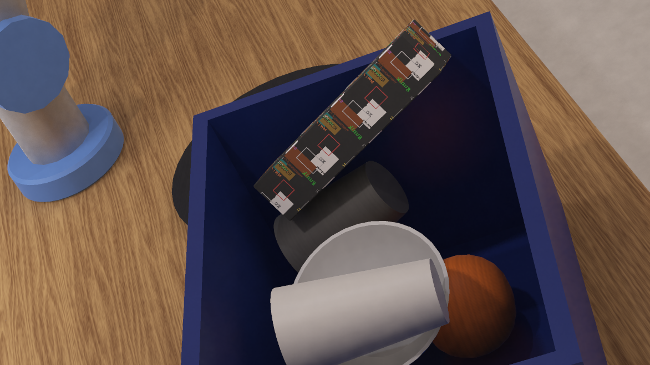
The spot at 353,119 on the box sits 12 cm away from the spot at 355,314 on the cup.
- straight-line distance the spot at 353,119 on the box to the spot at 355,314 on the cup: 12 cm
